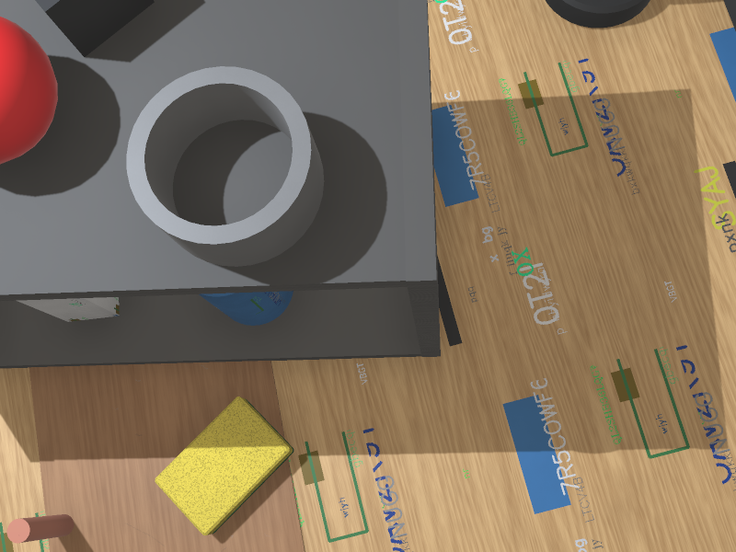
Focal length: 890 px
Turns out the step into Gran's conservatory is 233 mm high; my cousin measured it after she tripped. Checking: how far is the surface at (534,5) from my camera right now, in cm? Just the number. 83.8
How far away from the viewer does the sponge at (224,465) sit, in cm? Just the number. 74
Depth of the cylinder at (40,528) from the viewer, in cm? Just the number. 70.3
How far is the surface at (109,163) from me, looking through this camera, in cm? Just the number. 50.5
